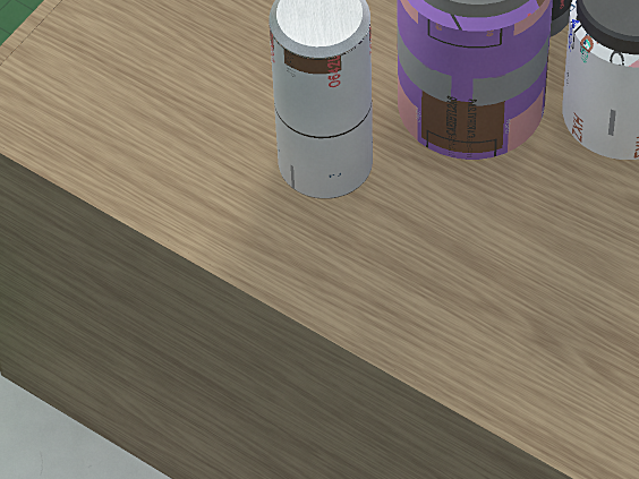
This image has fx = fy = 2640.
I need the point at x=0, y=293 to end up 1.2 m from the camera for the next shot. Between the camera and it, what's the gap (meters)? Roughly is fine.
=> I'd say 1.6 m.
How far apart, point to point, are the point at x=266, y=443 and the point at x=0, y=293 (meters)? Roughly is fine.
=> Straight line: 0.2 m.
